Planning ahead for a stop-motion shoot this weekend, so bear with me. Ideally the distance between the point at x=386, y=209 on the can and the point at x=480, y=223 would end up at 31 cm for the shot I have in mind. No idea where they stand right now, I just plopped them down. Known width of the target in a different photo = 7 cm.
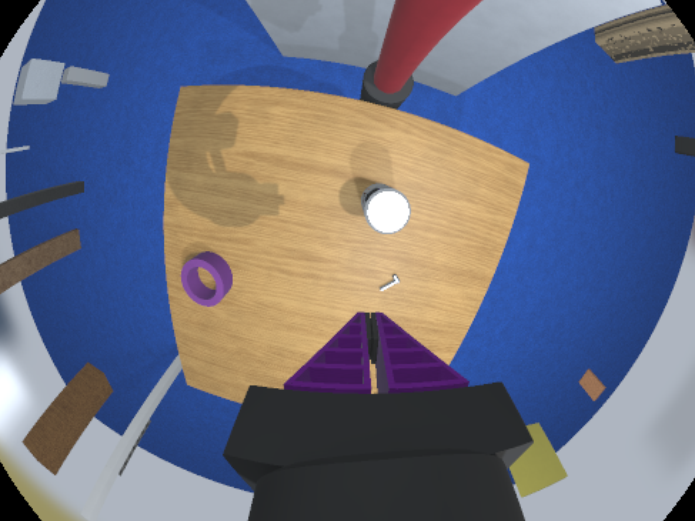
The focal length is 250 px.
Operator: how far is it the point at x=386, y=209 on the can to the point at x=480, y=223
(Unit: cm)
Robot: In the real scene, the point at x=386, y=209 on the can and the point at x=480, y=223 are separated by 25.4 cm, point to point.
